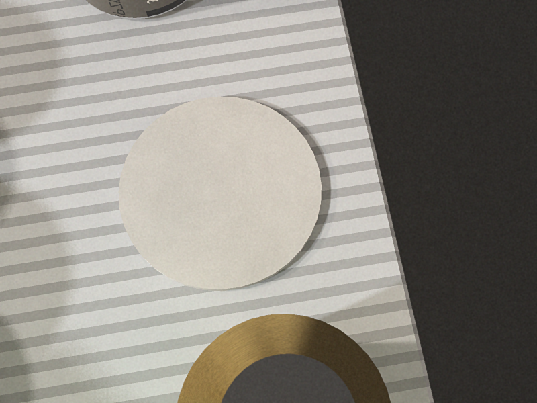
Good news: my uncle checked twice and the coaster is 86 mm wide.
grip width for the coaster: 86 mm
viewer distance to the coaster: 288 mm
